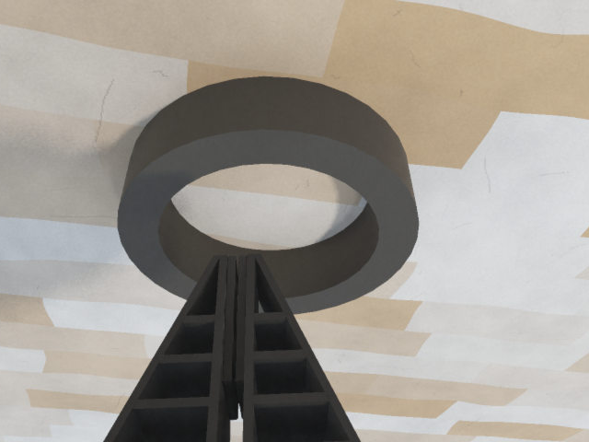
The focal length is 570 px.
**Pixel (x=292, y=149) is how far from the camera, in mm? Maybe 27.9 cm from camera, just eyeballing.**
165

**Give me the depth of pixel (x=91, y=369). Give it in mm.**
332

